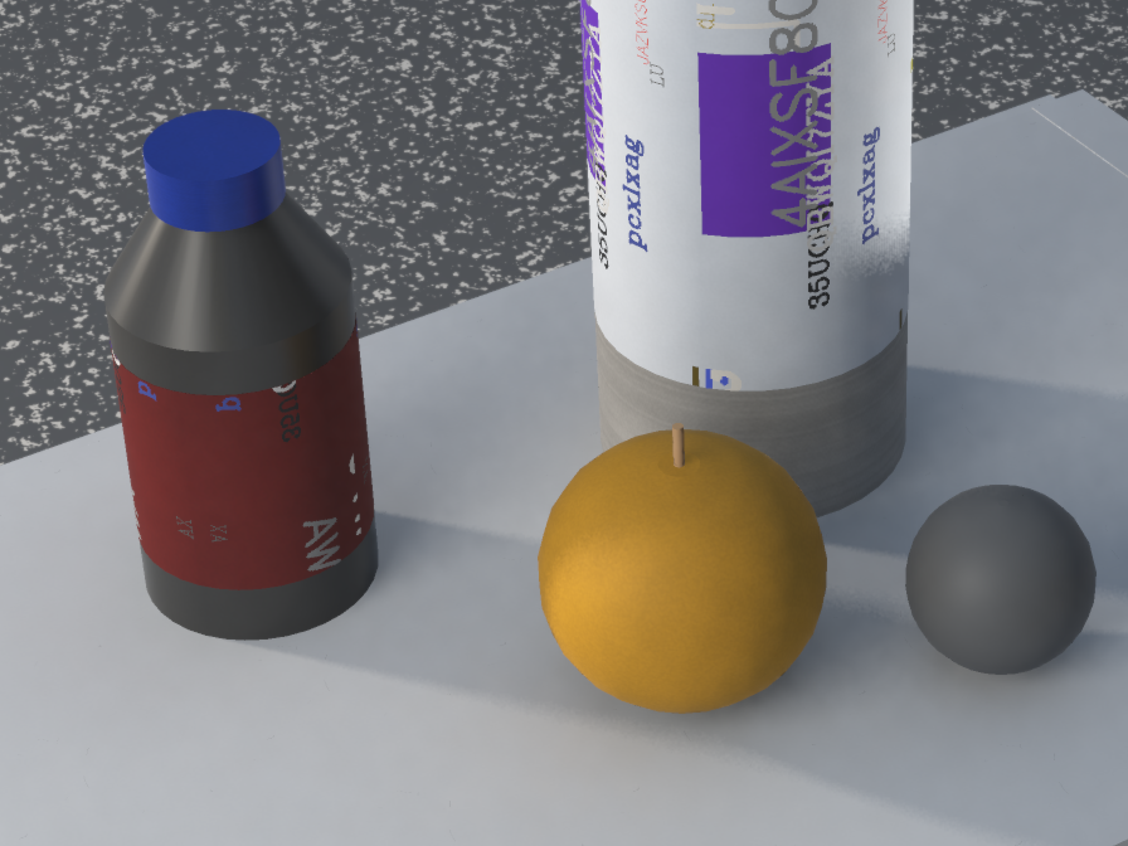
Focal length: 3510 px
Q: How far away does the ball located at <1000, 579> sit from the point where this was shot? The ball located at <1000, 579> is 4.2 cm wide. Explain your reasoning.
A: Real size = 4.2 cm (from the question)
Endpoints: (905, 579), (1095, 579)
Size in pixels = 1095 − 905 = 190 px
Distance from the camera = focal length × real size ÷ size in pixels = 3510 × 4.2 ÷ 190 = 77.6 cm
